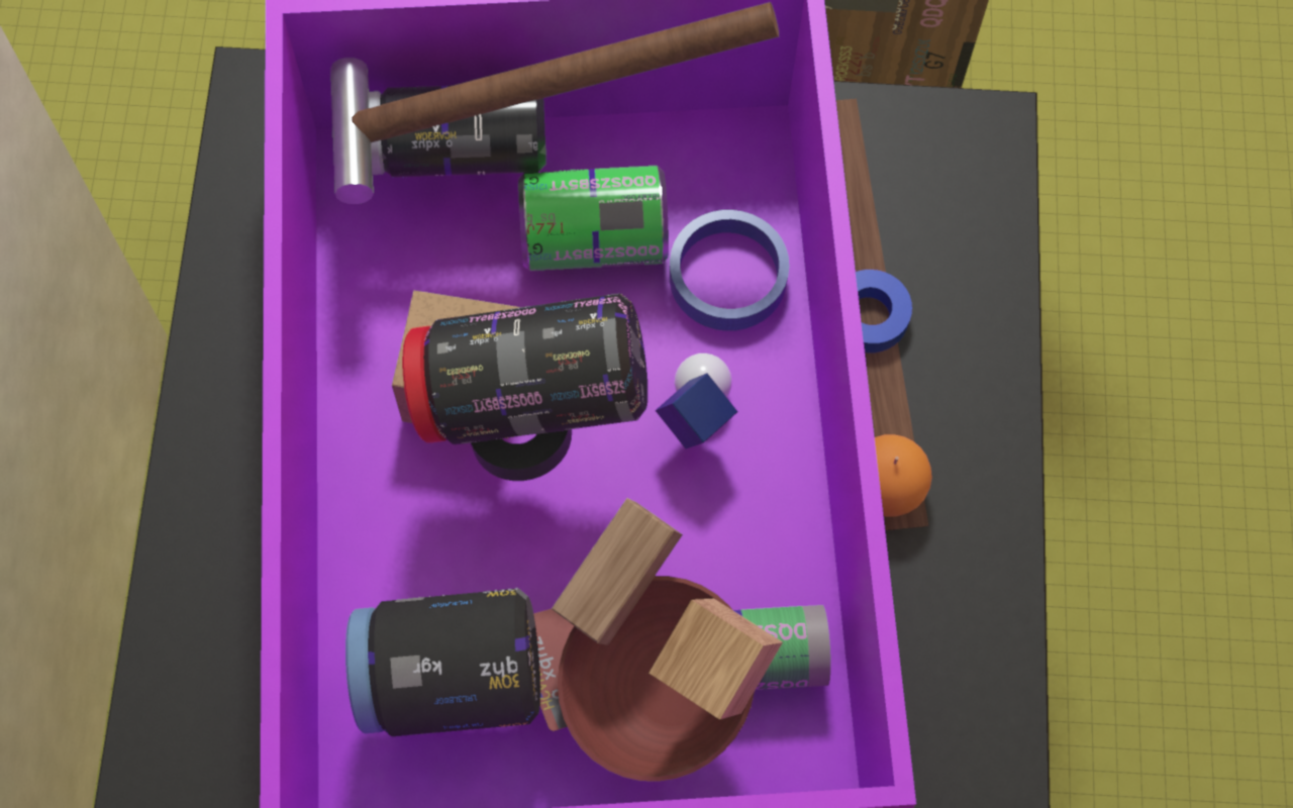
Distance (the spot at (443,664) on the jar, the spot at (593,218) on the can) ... 0.37 m.
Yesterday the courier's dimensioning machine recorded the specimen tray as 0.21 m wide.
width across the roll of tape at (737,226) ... 0.09 m.
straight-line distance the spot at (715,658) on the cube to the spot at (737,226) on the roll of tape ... 0.41 m.
